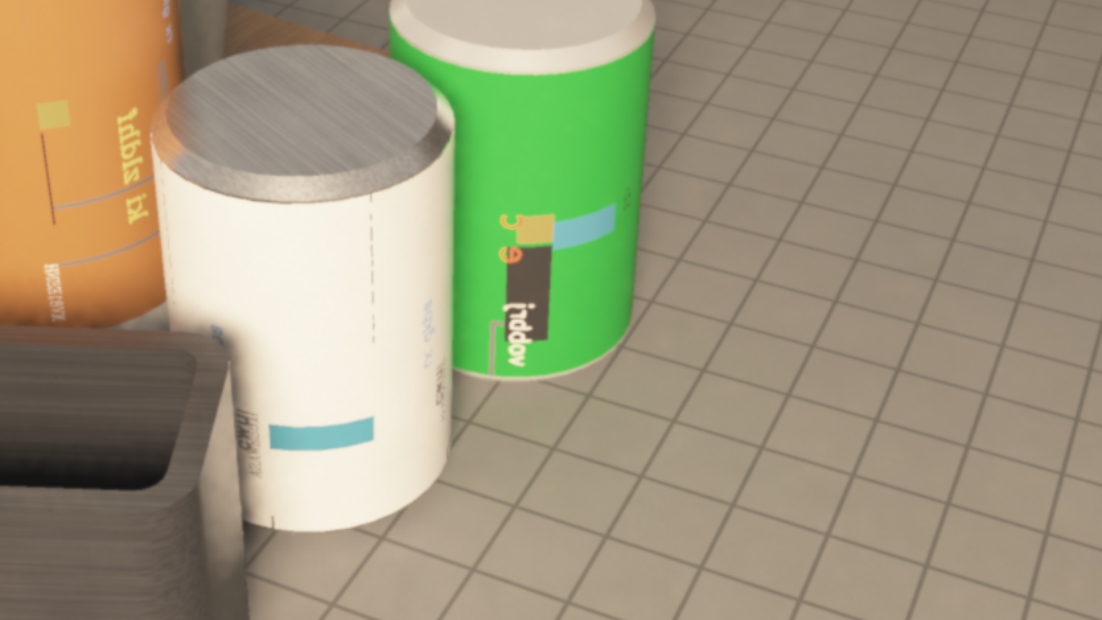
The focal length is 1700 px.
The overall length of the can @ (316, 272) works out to 13 cm.
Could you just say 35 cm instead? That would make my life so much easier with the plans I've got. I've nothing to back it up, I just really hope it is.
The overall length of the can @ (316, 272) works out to 13 cm.
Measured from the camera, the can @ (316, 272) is 40 cm away.
